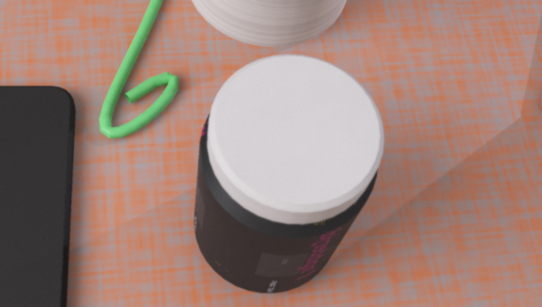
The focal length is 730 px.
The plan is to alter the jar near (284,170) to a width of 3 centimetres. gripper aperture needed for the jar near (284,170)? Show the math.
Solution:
Depth ≈ 25.6 cm
Opposite edges: (199, 153), (369, 195)
Apparent size = √((369 - 199)² + (195 - 153)²) = 175 px
Real size = depth · apparent size / focal length = 25.6 · 175 / 730 = 6.1 cm
